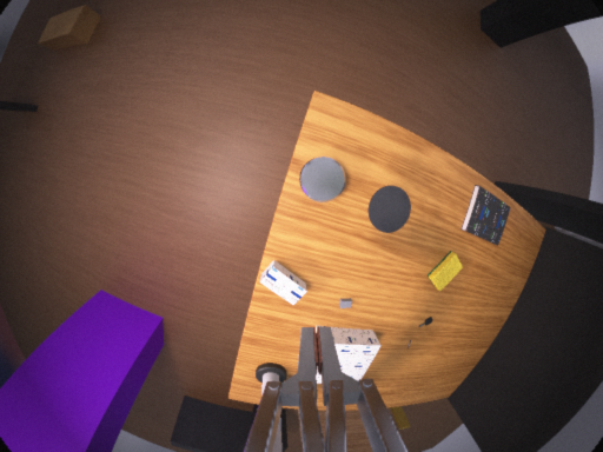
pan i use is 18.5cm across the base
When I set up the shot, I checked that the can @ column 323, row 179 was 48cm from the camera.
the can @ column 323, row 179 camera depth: 48cm
